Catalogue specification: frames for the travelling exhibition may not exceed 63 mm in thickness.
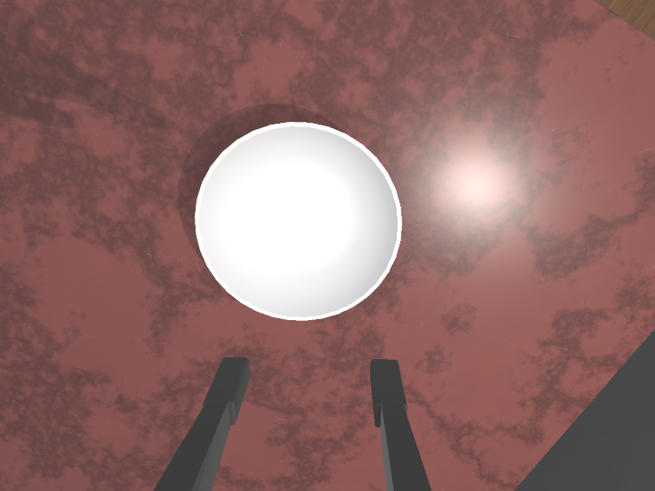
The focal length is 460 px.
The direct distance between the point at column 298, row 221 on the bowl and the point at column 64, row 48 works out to 215 mm.
